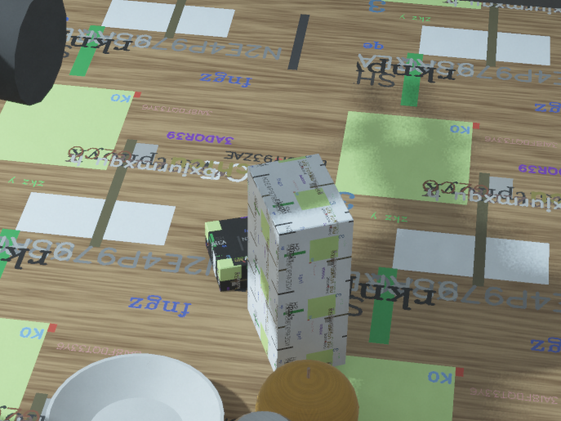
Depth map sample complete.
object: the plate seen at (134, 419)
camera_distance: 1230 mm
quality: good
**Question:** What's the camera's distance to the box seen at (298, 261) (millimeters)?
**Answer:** 1194 mm

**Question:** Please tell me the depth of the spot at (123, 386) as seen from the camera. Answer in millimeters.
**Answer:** 1252 mm

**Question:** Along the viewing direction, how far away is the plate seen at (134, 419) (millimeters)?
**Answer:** 1230 mm

